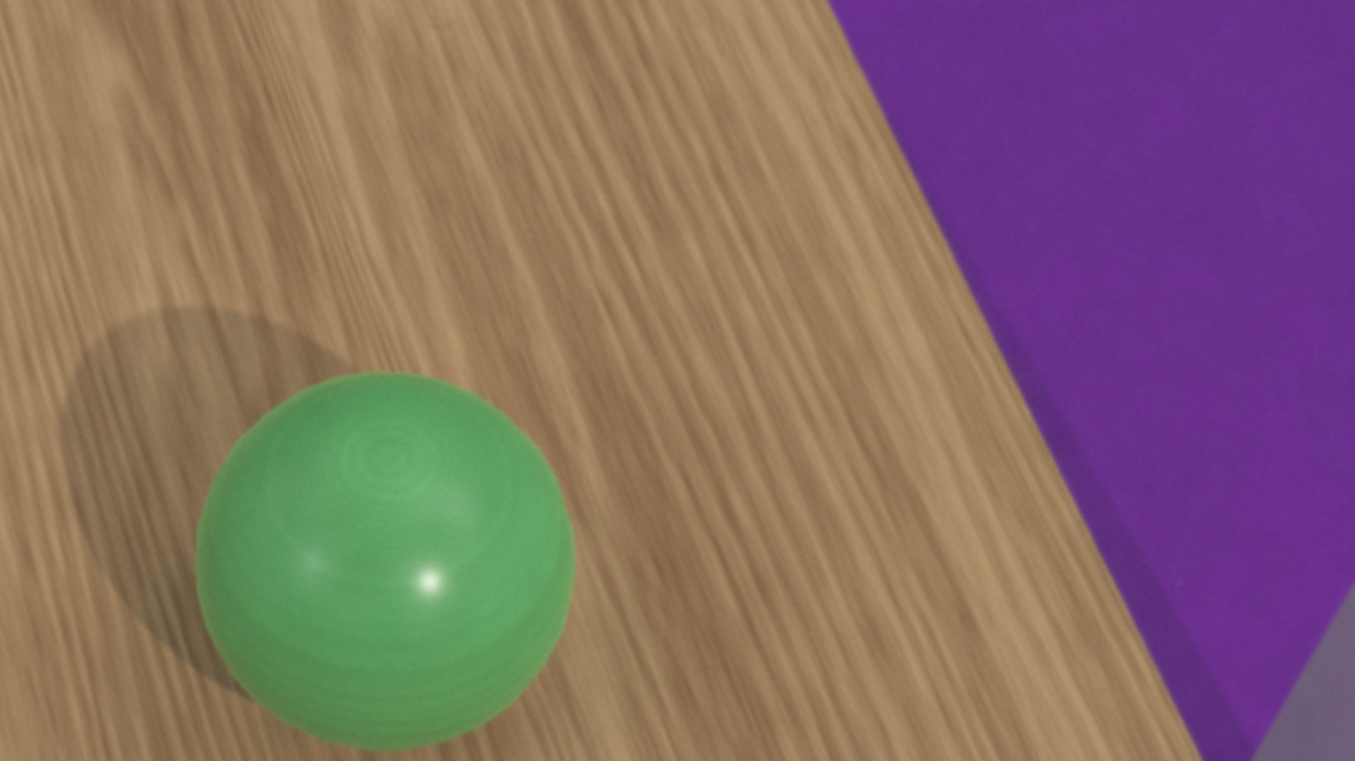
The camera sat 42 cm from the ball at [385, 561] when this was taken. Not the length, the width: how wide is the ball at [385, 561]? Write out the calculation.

Depth = 42.0 cm (your figure)
Edge pixels: (197, 561), (574, 561)
Span in the image = 574 - 197 = 377 px
Focal length ≈ 2910 px
True span = depth × span in the image / focal length = 42.0 × 377 / 2910 = 5.4 cm
